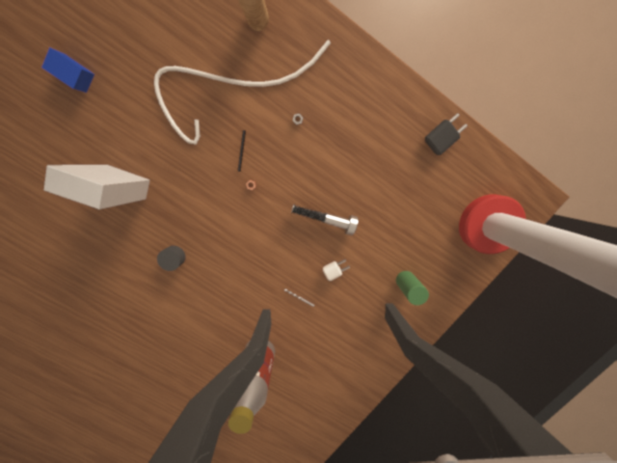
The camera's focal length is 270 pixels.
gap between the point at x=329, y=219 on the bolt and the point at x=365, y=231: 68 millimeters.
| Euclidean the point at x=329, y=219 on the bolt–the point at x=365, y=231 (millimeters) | 68 |
